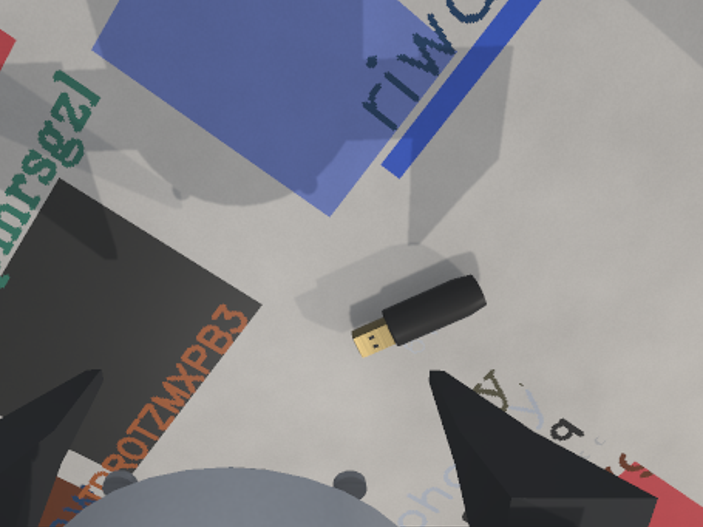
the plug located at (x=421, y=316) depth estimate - 16 centimetres
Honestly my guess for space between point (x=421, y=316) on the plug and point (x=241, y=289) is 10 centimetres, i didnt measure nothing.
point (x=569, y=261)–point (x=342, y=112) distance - 9 centimetres
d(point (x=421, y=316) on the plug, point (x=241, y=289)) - 6 centimetres
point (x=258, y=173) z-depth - 15 centimetres
